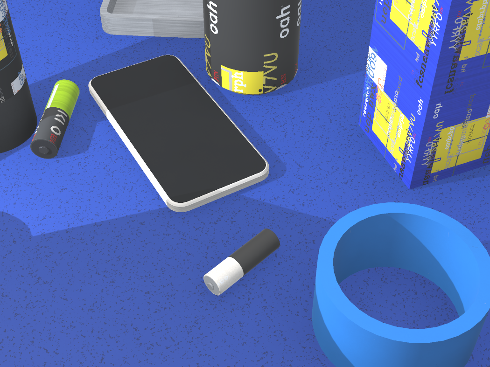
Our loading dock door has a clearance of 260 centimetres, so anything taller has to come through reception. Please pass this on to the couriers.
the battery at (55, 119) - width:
1.8 centimetres
